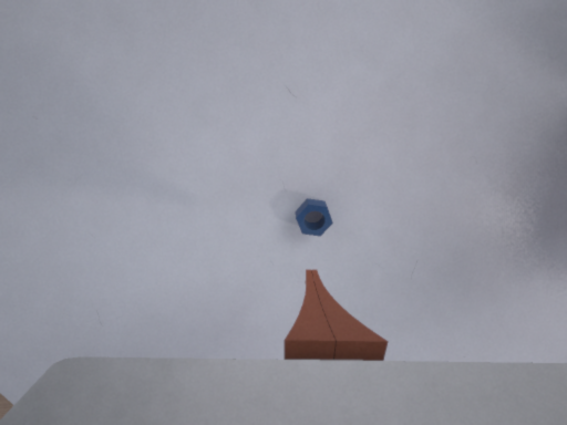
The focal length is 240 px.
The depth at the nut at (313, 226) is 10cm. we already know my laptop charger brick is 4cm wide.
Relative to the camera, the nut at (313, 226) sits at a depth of 10cm.
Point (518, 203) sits 10cm from the camera.
